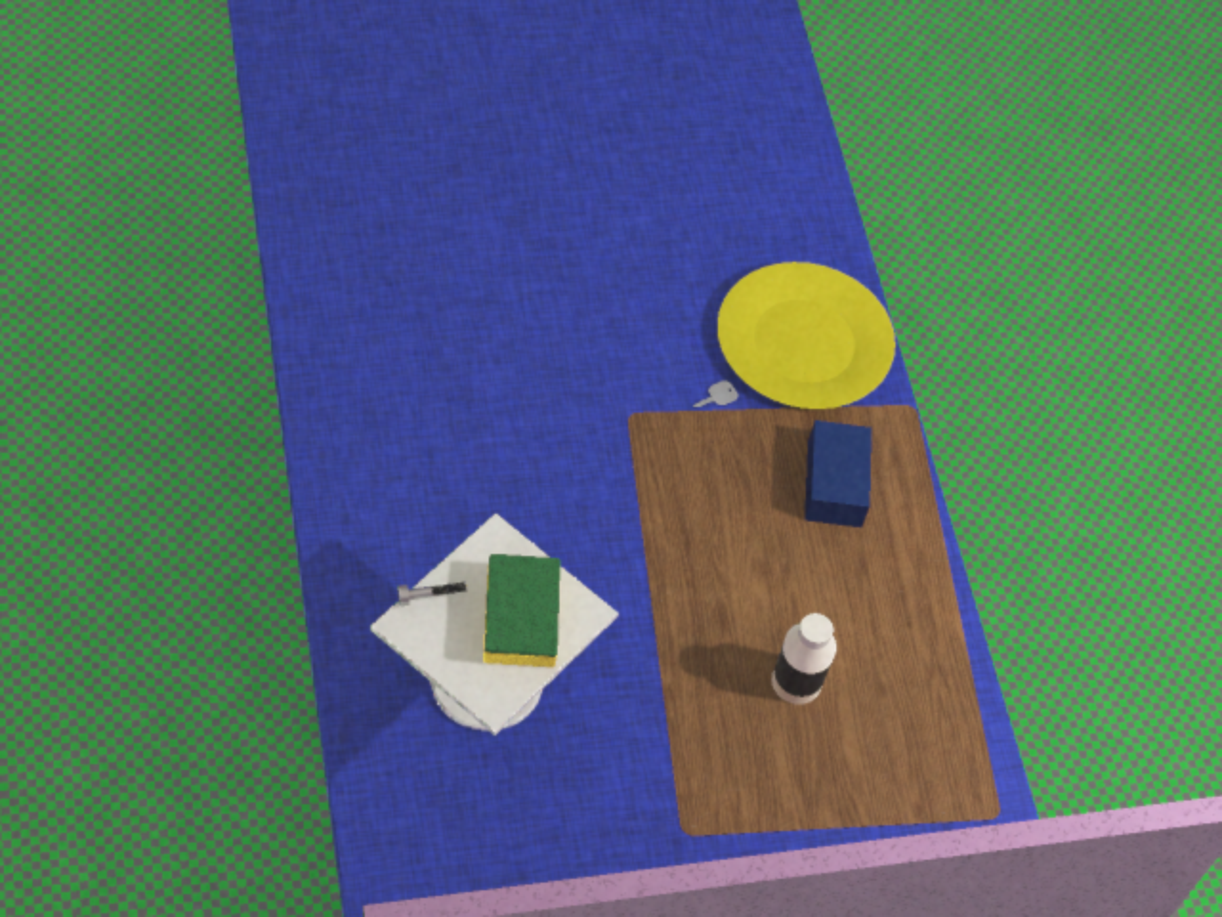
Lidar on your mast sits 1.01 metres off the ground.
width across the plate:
0.18 metres
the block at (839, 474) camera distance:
2.32 metres
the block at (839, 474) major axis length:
0.1 metres
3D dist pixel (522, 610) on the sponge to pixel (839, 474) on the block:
0.4 metres
